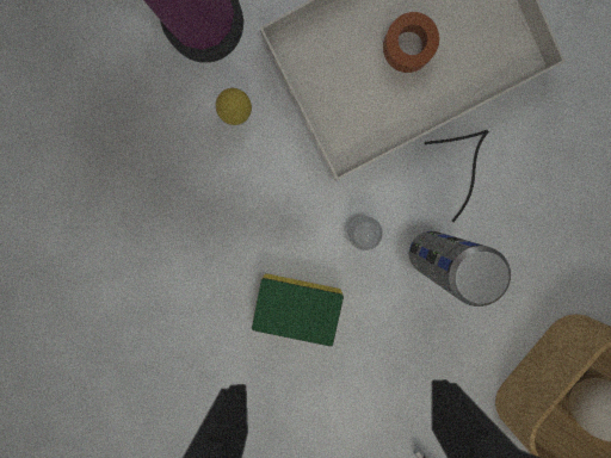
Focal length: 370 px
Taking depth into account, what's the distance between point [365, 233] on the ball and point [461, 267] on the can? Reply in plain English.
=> The distance from point [365, 233] on the ball to point [461, 267] on the can is 5 inches.
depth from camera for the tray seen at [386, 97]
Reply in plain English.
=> The tray seen at [386, 97] is at a depth of 17 inches.
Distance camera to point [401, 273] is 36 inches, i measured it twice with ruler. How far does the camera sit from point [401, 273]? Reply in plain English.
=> The range from the camera to point [401, 273] is 36 inches.
